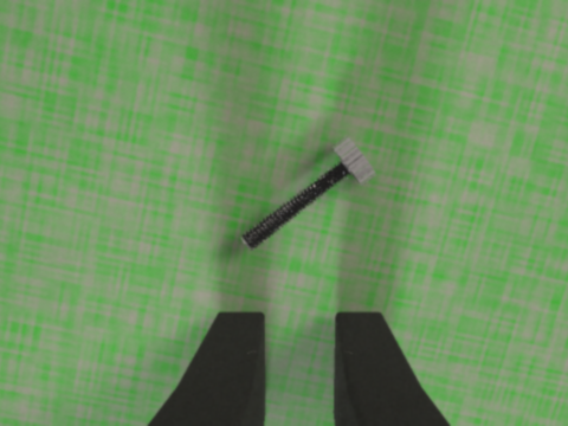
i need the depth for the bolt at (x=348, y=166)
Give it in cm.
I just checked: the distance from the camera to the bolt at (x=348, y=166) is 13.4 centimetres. 13.4 centimetres
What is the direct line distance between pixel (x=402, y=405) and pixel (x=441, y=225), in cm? 6 centimetres
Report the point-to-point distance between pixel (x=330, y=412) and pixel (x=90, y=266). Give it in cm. 7.6 centimetres
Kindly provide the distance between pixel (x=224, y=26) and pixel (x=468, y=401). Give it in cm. 12.1 centimetres
